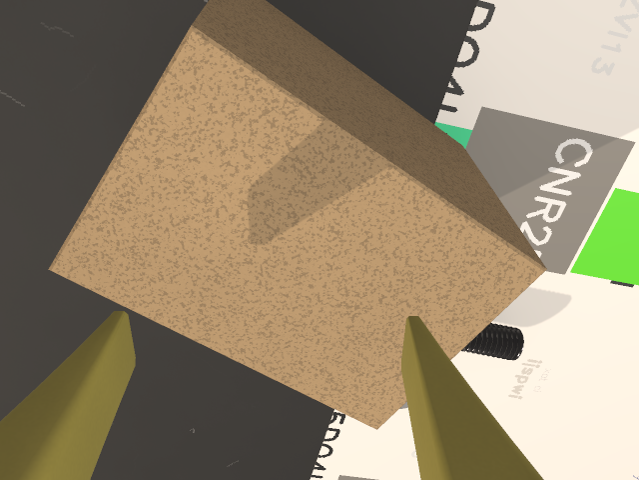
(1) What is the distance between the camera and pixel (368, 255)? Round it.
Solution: 16 cm
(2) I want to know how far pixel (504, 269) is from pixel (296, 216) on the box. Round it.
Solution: 6 cm
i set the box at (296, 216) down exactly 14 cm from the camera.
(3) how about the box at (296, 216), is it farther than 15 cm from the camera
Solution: no
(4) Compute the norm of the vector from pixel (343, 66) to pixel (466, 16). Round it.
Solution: 5 cm
